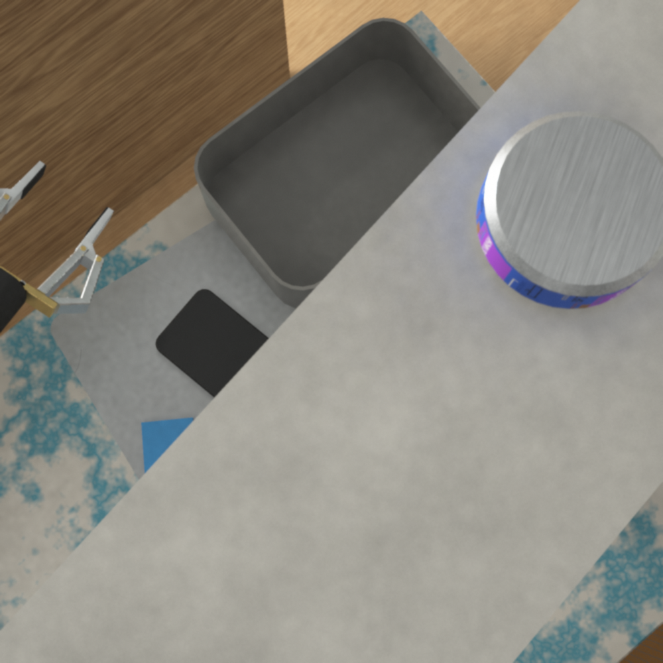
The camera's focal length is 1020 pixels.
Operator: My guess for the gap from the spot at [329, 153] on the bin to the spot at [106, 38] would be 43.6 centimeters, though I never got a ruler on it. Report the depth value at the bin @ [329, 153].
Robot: I'd say 103.1 centimeters.
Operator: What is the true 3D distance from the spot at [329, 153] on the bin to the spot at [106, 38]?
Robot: Somewhere around 37.6 centimeters.
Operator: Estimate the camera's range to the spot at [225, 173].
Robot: Approximately 102.7 centimeters.
